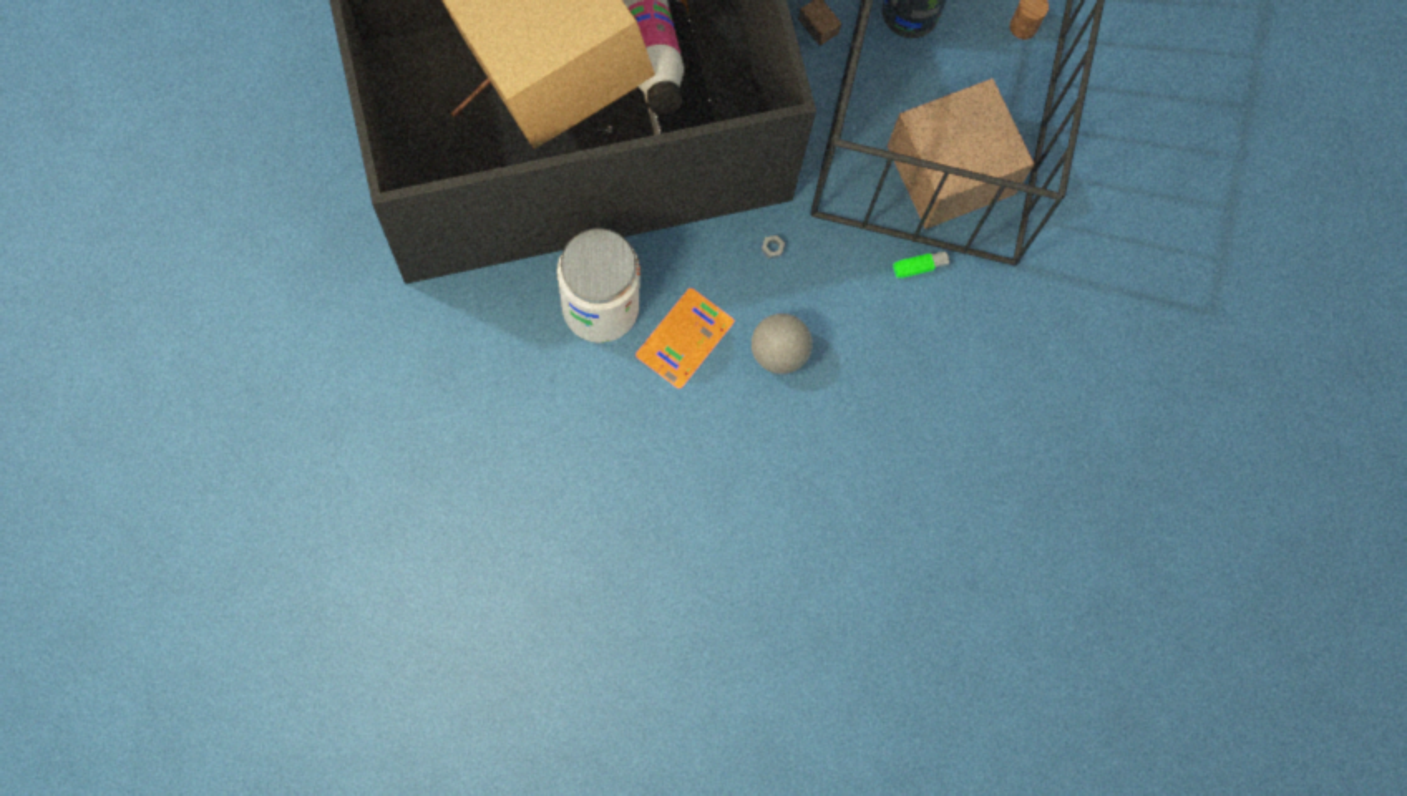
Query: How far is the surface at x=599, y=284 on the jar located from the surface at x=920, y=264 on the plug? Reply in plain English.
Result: Between the surface at x=599, y=284 on the jar and the surface at x=920, y=264 on the plug, the distance is 0.33 meters.
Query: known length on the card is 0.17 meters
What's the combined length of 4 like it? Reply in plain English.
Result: That comes to 0.68 meters.
